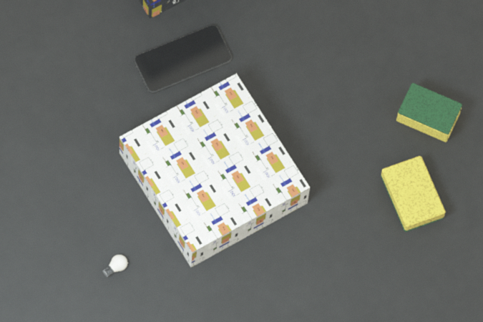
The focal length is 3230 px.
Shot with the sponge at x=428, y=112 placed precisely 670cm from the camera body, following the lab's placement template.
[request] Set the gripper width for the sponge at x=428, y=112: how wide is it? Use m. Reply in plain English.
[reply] The width of the sponge at x=428, y=112 is 0.12 m.
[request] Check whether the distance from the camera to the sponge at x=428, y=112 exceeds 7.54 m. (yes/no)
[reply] no
